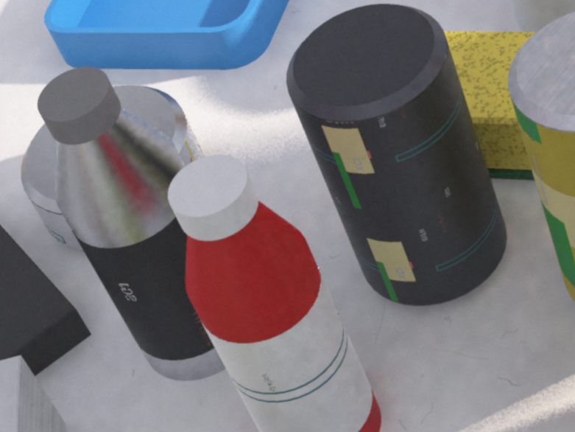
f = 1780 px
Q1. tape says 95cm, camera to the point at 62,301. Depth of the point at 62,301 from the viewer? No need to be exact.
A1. It's 95cm away.

